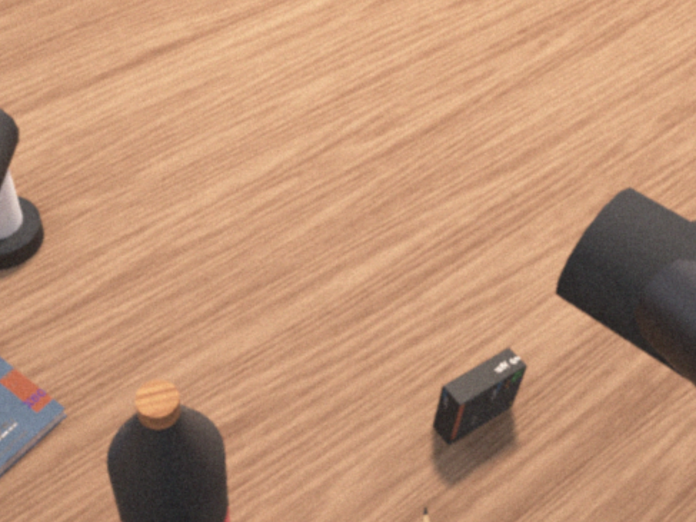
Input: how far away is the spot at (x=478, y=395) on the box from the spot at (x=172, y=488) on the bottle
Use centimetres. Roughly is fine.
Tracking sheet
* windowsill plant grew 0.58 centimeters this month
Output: The spot at (x=172, y=488) on the bottle and the spot at (x=478, y=395) on the box are 37 centimeters apart.
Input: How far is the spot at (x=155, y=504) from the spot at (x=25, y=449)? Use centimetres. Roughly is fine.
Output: The direct distance between the spot at (x=155, y=504) and the spot at (x=25, y=449) works out to 34 centimeters.
